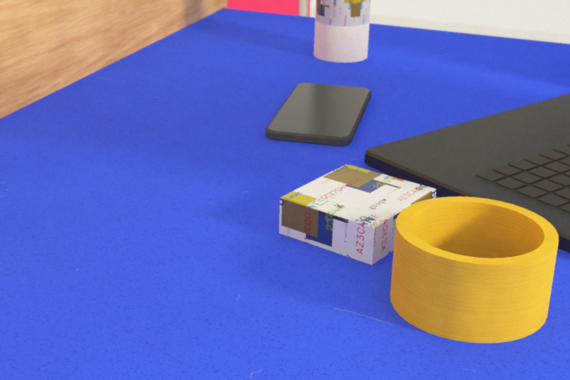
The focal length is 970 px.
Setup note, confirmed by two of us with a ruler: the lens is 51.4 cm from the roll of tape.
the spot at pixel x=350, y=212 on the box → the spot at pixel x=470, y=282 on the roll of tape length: 12.3 cm.
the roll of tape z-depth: 51.4 cm.
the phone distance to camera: 85.9 cm.
